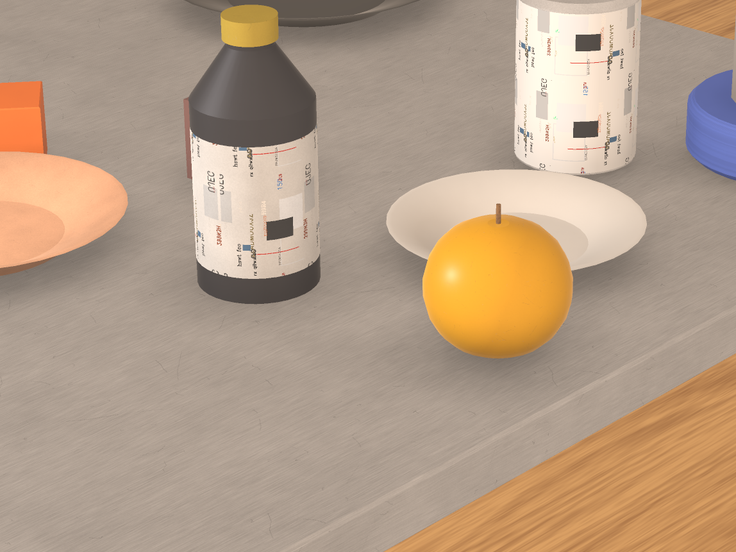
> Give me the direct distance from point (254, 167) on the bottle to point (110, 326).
Roughly 0.11 m
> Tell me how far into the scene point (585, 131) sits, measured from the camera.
Roughly 1.39 m
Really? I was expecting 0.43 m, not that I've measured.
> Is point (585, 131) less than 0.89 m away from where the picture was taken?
No
